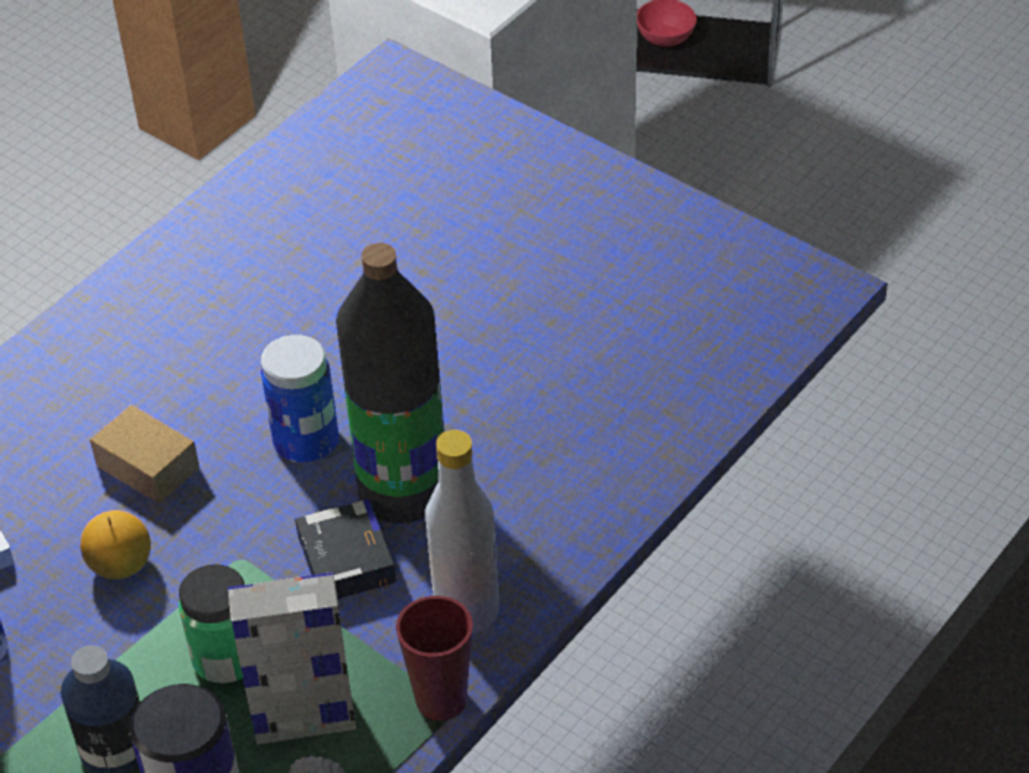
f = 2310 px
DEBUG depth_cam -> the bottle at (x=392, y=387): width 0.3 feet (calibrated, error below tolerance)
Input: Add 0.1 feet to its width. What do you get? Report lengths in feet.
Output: 0.4 feet.
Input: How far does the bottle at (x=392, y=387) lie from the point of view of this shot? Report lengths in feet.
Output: Around 7.4 feet.
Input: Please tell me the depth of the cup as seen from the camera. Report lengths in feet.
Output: Around 7 feet.
